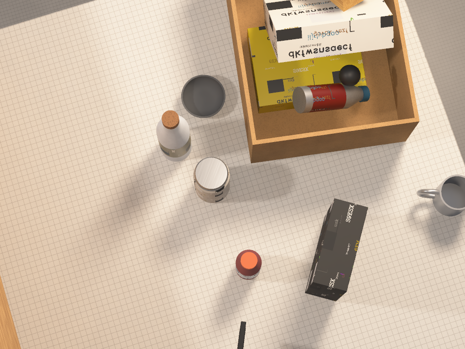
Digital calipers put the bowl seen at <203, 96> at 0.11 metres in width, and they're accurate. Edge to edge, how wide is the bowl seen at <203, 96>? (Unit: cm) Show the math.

Physical size = 11.0 cm (given)
There's nothing to calculate: the width is 11.0 cm.
